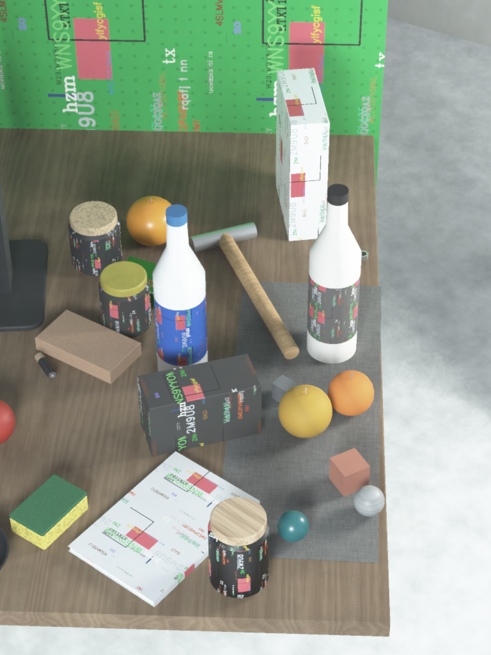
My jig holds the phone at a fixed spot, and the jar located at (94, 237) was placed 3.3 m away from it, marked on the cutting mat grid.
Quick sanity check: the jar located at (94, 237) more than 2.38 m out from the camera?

Yes

